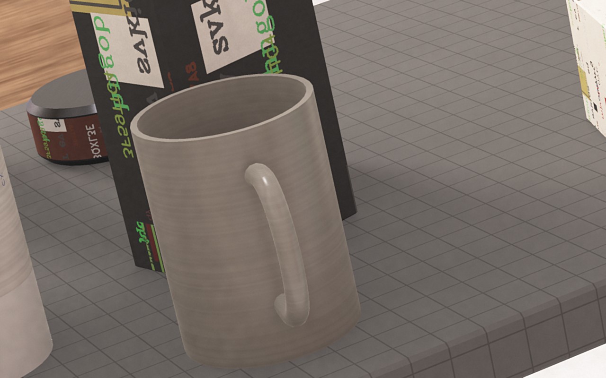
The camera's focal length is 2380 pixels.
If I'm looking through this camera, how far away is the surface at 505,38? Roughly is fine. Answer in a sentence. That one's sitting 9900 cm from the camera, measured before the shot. 9900 cm can't be right. It looks like about 141 cm.
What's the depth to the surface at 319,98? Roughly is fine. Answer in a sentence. It's roughly 116 cm from the lens.
